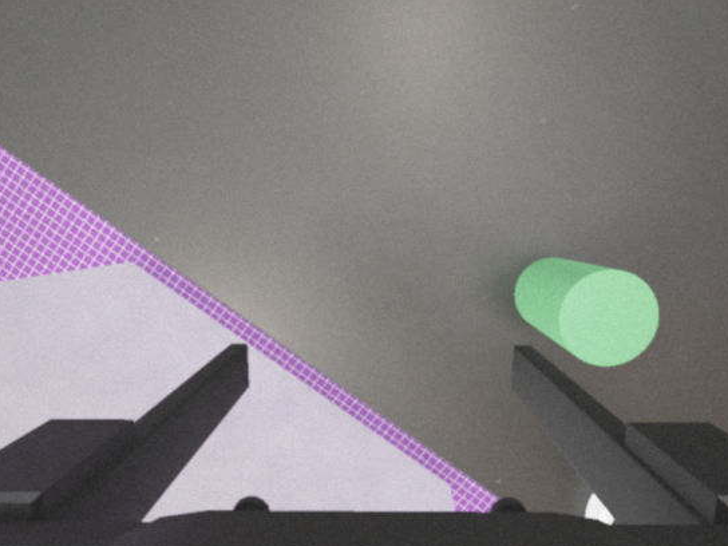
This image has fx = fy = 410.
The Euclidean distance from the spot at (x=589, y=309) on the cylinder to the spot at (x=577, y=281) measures 17 mm.
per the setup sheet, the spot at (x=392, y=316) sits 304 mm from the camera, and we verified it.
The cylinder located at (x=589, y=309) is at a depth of 215 mm.
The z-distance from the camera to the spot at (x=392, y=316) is 304 mm.
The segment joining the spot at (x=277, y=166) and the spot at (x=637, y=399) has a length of 317 mm.
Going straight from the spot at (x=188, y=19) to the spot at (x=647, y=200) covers 343 mm.
